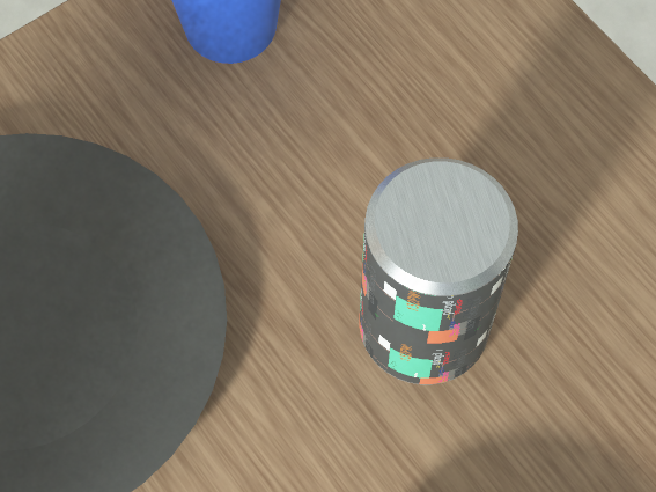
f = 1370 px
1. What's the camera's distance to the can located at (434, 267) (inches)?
22.8 inches
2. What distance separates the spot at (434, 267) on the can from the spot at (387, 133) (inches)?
7.2 inches
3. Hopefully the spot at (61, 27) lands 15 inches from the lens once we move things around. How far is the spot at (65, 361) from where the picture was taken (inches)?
27 inches
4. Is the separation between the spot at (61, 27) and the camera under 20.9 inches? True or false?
false
